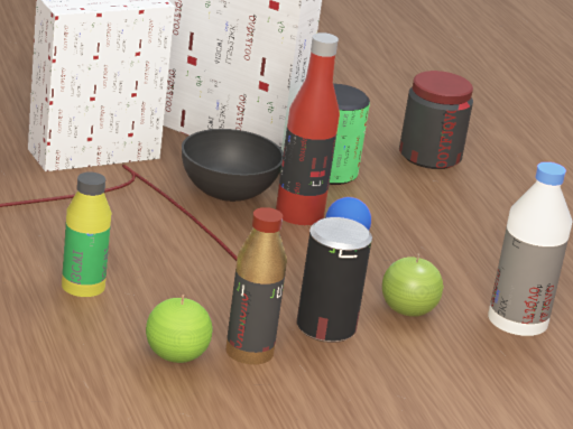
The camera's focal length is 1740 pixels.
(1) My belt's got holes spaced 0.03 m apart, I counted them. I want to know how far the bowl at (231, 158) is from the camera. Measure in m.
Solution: It's roughly 2.19 m from the lens.
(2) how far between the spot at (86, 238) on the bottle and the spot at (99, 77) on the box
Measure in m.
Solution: That's roughly 0.32 m.
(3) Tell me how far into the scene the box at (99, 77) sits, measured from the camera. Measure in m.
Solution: Roughly 2.11 m.
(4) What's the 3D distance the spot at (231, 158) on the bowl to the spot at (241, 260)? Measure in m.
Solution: 0.44 m
